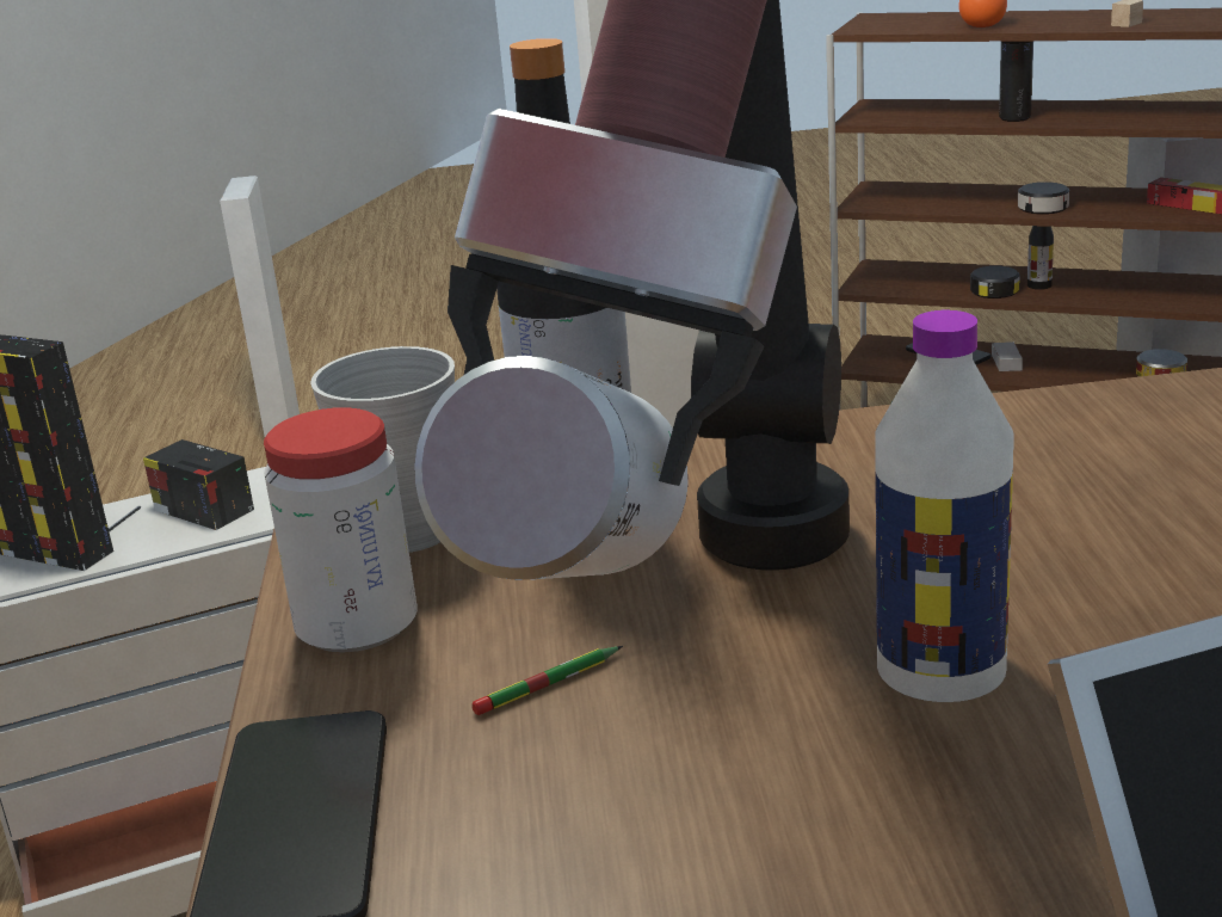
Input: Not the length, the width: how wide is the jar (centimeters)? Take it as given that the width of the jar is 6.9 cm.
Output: 6.9 cm
